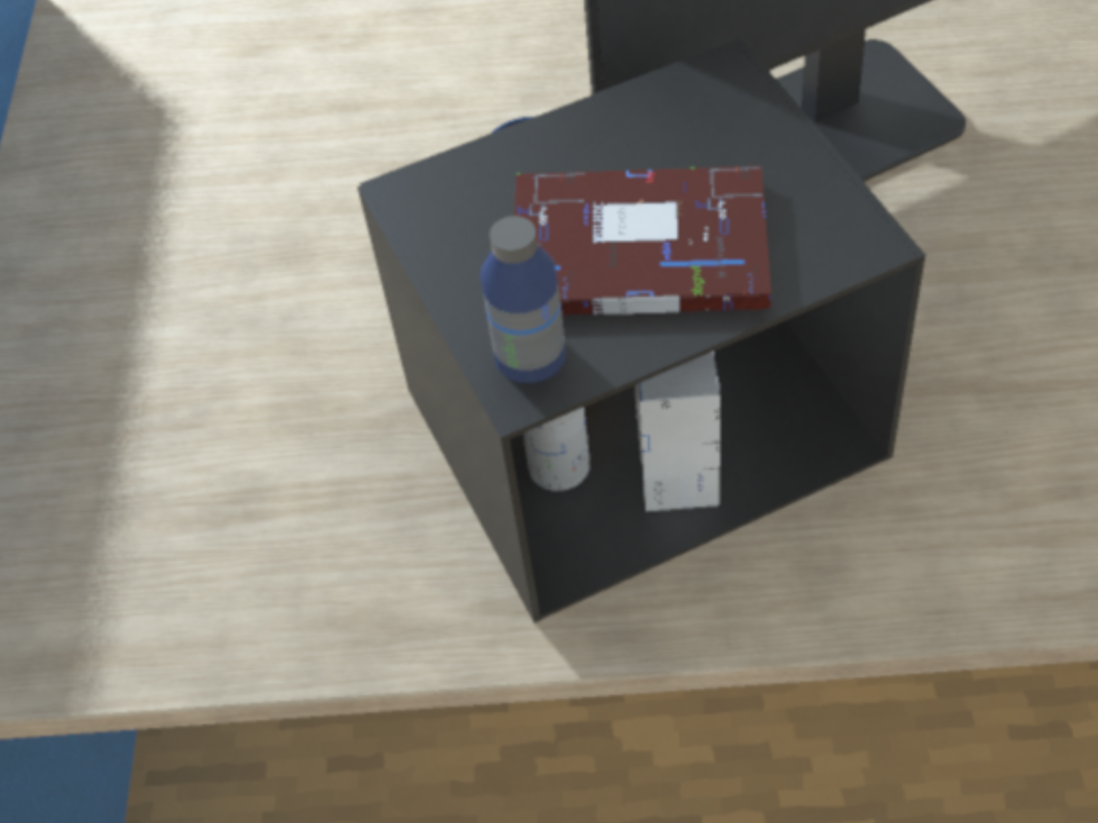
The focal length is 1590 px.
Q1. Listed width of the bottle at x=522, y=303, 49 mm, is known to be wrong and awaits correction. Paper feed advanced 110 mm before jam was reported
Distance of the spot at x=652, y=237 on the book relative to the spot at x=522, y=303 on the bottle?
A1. 164 mm.

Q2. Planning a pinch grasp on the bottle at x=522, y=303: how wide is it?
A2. 48 mm.

